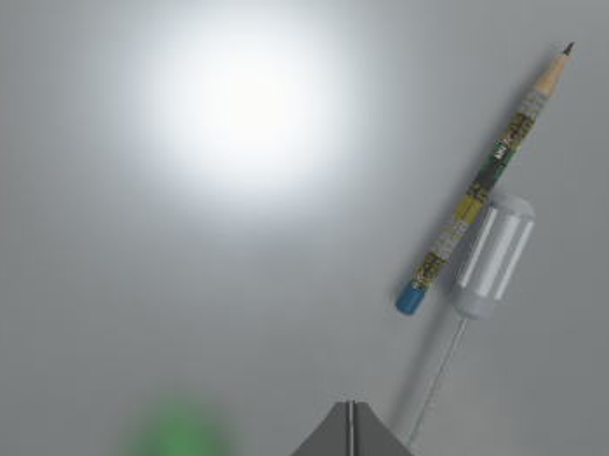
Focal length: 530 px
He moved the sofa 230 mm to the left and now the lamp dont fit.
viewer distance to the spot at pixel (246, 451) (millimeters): 186
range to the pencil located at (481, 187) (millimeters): 163
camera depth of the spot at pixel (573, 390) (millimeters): 205
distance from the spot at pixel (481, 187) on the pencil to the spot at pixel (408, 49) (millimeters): 47
